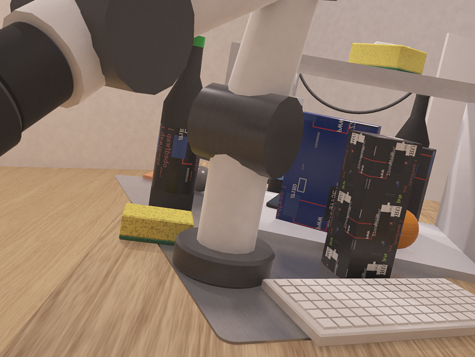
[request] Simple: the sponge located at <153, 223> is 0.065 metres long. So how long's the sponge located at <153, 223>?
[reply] 0.065 metres
